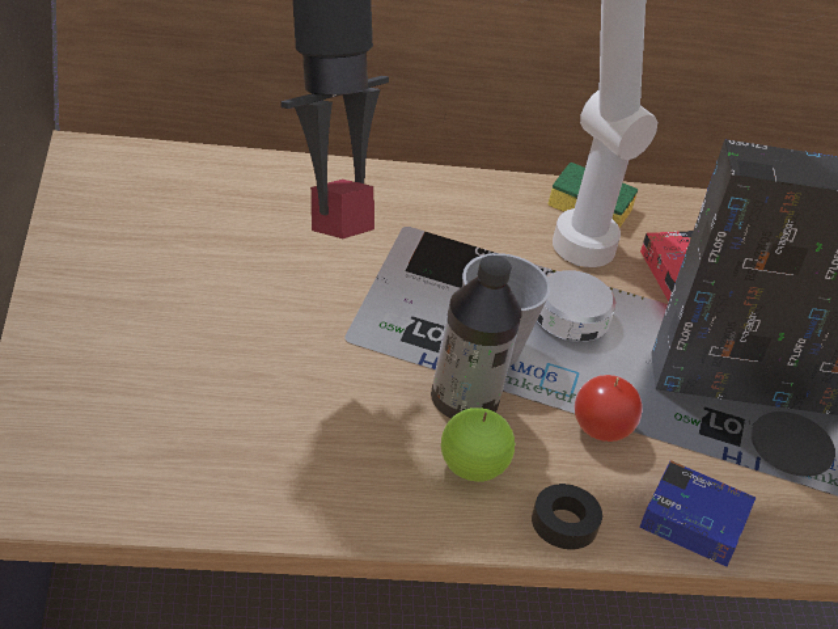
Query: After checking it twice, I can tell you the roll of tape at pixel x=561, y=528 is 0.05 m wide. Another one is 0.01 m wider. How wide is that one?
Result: 0.06 m
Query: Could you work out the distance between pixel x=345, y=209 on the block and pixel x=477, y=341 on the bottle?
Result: 0.14 m
